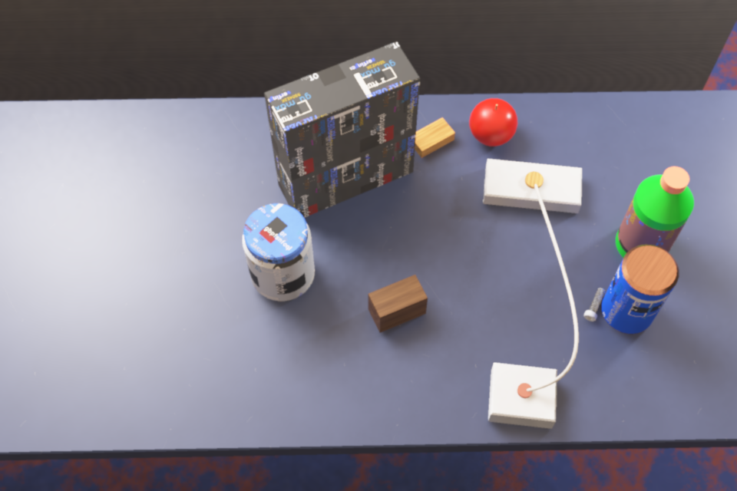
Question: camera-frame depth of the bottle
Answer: 1.18 m.

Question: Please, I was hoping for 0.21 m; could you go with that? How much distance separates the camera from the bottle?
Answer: 1.18 m.

